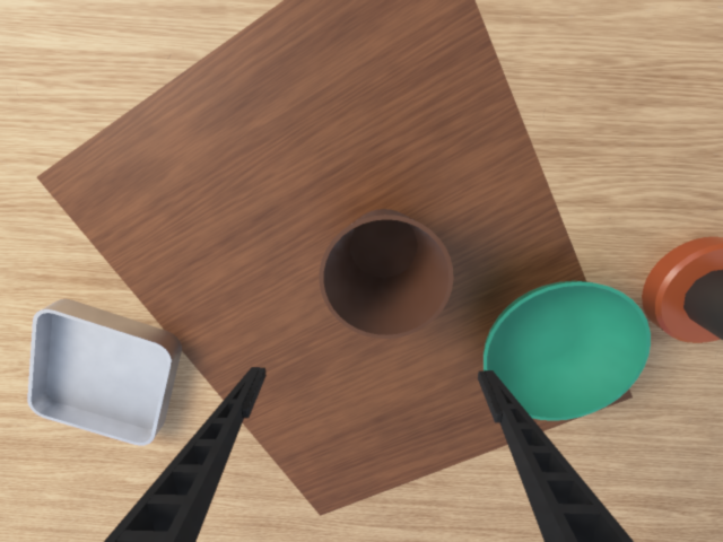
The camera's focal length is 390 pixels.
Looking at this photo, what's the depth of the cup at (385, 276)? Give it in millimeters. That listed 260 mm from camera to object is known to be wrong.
337 mm
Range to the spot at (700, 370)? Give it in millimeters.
366 mm
